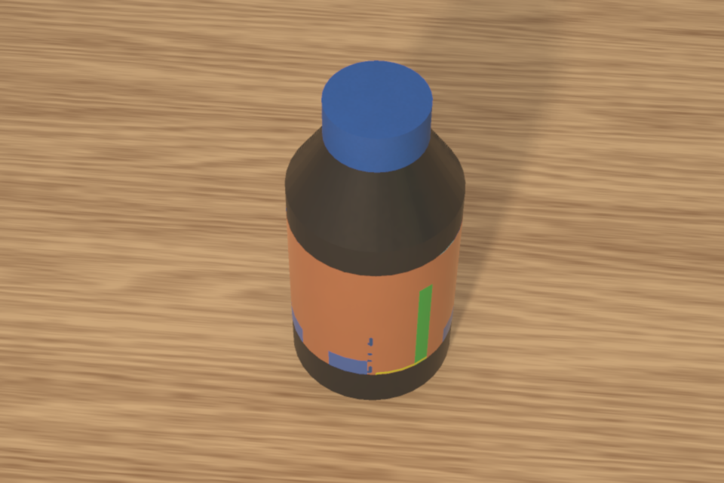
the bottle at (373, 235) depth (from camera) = 0.355 metres
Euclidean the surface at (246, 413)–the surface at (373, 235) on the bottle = 0.089 metres
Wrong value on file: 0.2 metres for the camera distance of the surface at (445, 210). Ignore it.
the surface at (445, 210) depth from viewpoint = 0.362 metres
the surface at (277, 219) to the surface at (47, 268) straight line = 0.082 metres
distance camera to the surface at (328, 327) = 0.391 metres
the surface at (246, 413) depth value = 0.412 metres
